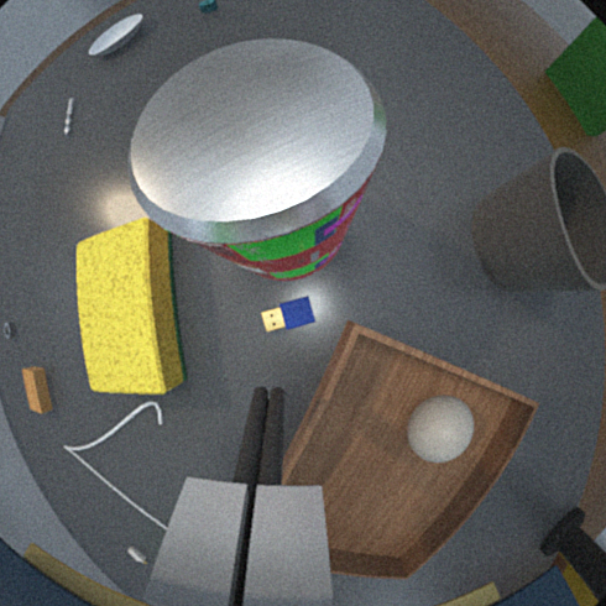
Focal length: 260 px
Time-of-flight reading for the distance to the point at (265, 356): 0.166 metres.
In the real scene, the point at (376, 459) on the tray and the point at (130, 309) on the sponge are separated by 0.193 metres, point to point.
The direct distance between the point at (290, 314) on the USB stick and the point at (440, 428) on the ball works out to 0.11 metres.
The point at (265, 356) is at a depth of 0.166 metres.
